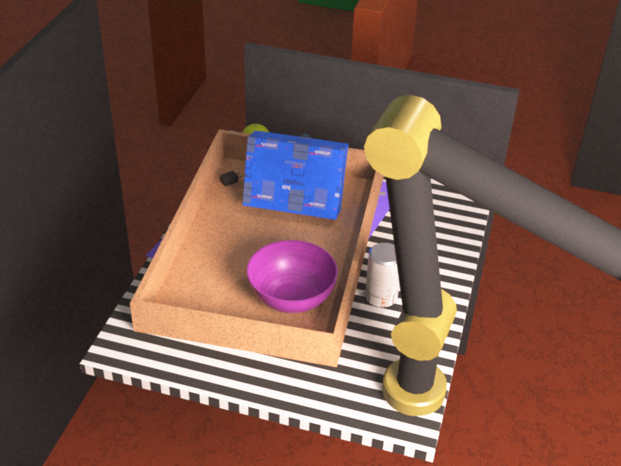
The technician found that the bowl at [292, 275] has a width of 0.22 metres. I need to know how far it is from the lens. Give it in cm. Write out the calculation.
Physical size = 22.0 cm (your figure)
Opposite edges: (248, 276), (336, 276)
Size in the image = 336 - 248 = 88 px
Focal length ≈ 910 px
Depth = focal length × physical size / size in the image = 910 × 22.0 / 88 = 227.5 cm
